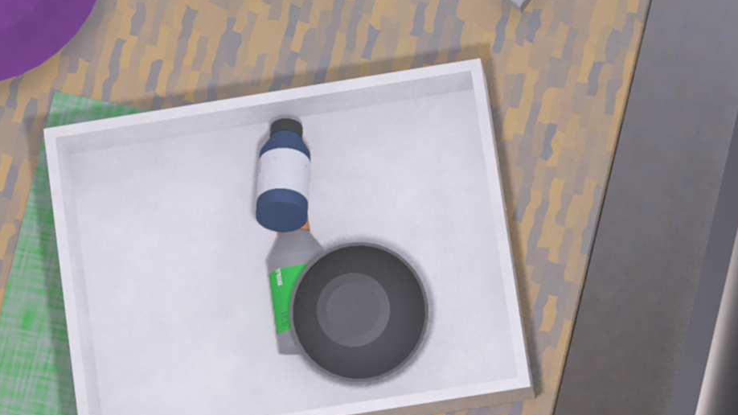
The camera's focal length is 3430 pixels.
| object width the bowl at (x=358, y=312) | 0.4 ft. |
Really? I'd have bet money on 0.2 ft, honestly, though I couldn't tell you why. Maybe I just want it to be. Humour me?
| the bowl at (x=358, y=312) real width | 0.4 ft. |
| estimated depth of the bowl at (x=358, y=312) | 10 ft. |
